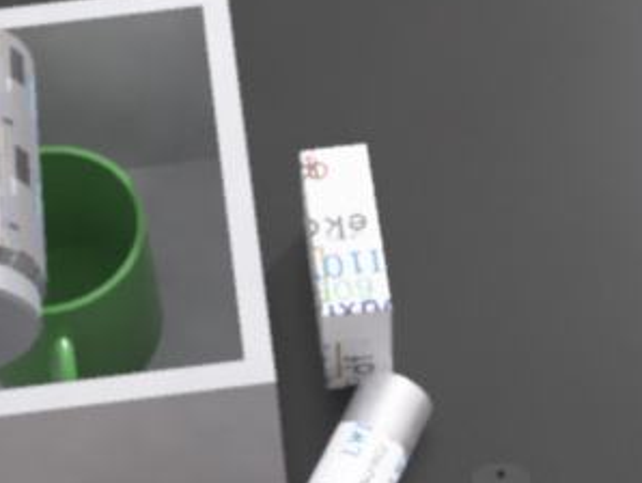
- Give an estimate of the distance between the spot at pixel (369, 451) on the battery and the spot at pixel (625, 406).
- About 12.3 cm
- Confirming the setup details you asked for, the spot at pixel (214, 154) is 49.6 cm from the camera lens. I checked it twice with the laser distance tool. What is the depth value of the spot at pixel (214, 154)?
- 49.6 cm
